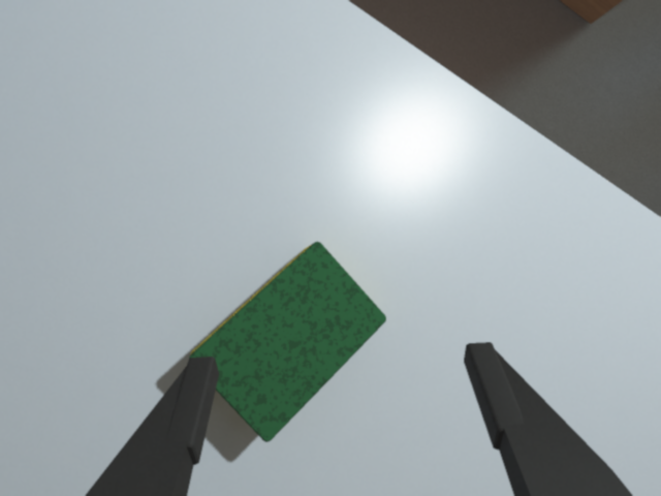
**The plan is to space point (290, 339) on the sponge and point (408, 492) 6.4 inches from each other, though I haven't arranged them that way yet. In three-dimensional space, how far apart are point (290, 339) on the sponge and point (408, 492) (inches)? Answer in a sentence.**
It's about 5.8 inches.

